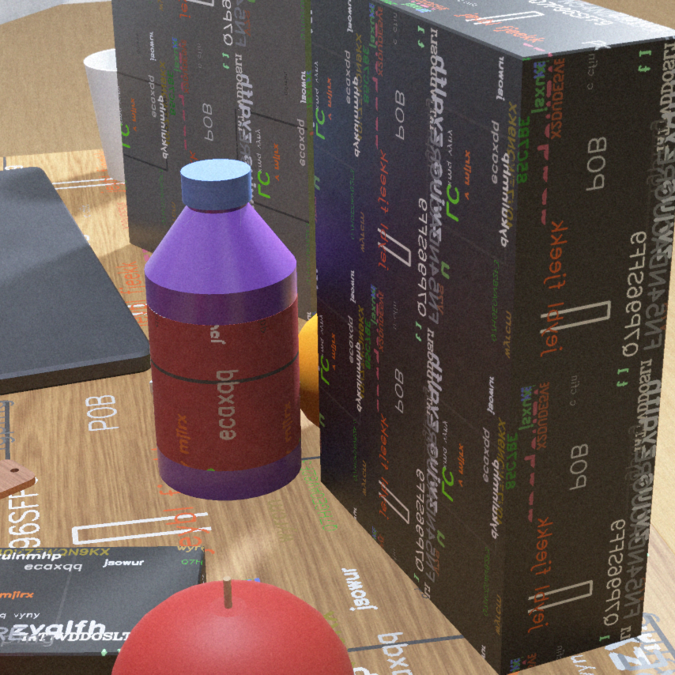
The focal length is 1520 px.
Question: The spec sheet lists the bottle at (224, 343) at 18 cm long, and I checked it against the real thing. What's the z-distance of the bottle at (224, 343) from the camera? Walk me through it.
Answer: Real size = 18.0 cm, as given
Opposite edges: (215, 160), (229, 499)
Size in pixels = sqrt((229 - 215)^2 + (499 - 160)^2) = 339 px
Depth = focal length * real size / size in pixels = 1520 * 18.0 / 339 = 80.7 cm
